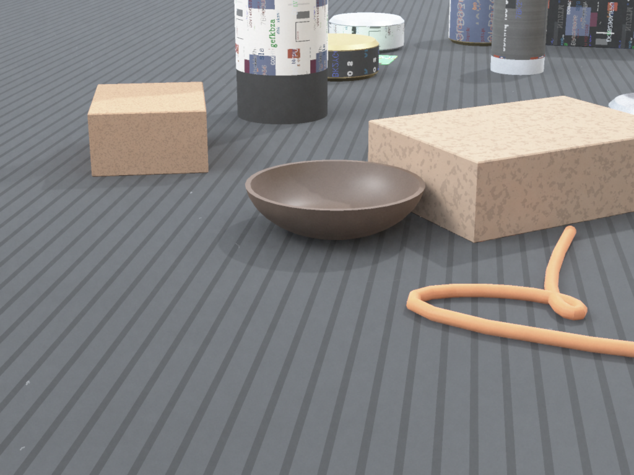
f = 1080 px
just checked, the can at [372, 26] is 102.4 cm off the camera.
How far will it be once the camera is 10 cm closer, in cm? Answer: 92.4
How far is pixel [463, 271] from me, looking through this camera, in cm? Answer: 48.7
